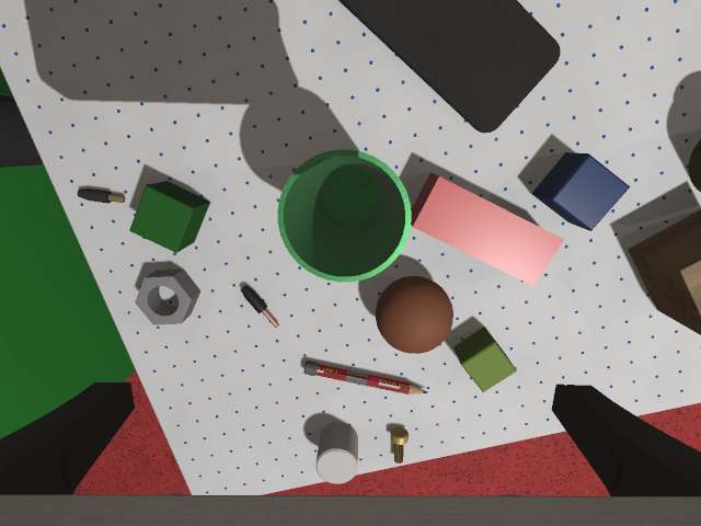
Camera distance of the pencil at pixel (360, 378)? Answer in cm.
It's about 36 centimeters away.
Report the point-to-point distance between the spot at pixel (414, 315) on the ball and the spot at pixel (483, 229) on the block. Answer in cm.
It comes to 7.4 centimeters.
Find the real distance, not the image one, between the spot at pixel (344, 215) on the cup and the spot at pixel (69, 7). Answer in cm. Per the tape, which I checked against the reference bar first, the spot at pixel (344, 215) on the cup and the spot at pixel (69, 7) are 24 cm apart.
You said it's 24 centimeters.
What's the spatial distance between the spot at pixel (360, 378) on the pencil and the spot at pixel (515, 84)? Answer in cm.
It comes to 25.1 centimeters.
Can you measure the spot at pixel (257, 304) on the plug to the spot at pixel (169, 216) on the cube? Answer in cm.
9.5 centimeters
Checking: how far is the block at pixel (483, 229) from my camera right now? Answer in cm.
Depth: 30 centimeters.
